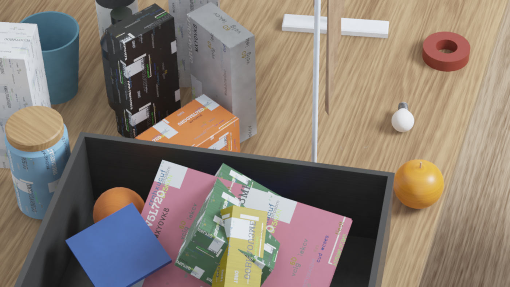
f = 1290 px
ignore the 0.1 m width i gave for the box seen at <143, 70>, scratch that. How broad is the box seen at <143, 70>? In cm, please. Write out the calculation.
Depth ≈ 173.5 cm
Edges: (110, 75), (177, 66)
Apparent size = √((177 − 110)² + (75 − 66)²) = 68 px
Physical size = depth × apparent size / focal length = 173.5 × 68 / 1290 = 9.1 cm
